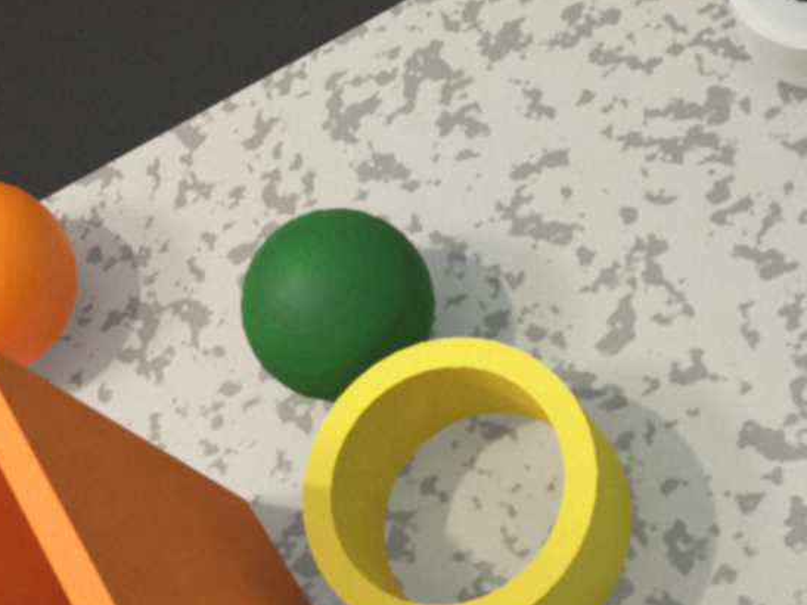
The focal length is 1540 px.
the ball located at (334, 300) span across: 6 centimetres
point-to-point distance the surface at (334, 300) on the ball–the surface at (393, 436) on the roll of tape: 5 centimetres
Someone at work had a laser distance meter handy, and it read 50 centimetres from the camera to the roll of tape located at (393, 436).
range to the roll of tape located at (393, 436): 50 centimetres
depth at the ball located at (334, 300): 48 centimetres
